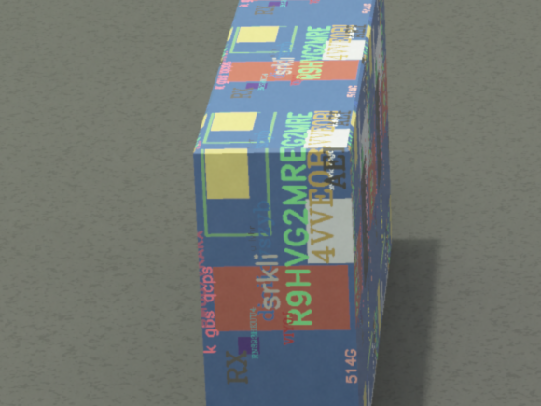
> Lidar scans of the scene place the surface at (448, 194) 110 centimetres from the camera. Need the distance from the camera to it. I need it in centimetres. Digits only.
110
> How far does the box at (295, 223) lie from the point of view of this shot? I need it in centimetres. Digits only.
87
